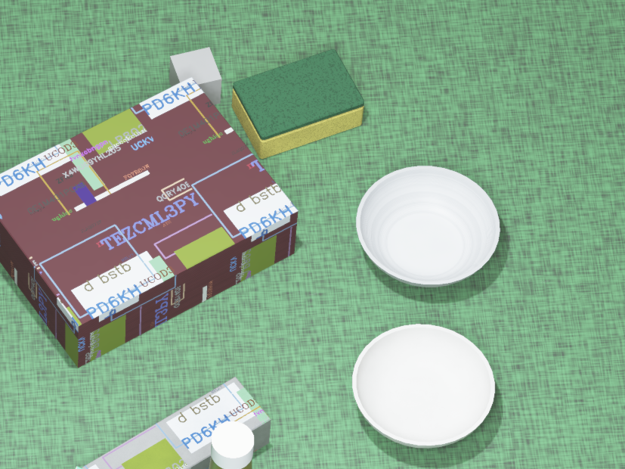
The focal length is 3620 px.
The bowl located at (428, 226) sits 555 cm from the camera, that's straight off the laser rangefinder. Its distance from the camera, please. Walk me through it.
Distance from the camera = 555.0 cm, as given
No estimate is needed, so the answer is 555.0 cm.
